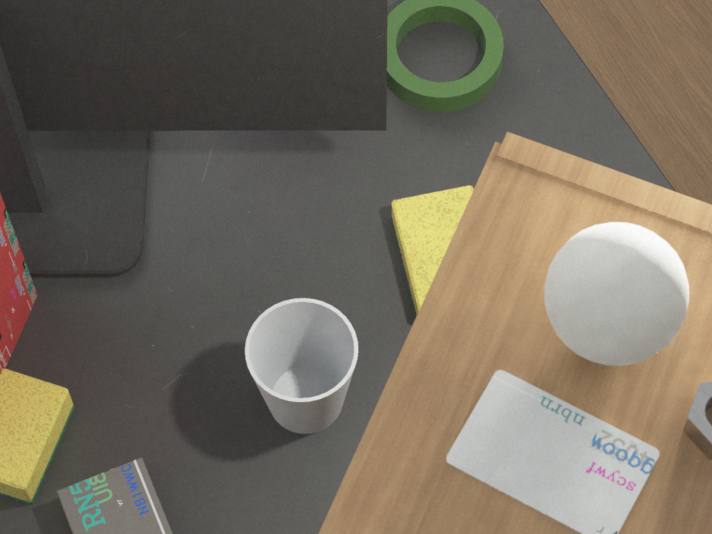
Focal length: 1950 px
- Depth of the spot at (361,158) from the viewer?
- 63.8 inches
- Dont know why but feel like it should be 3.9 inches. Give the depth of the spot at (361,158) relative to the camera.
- 63.8 inches
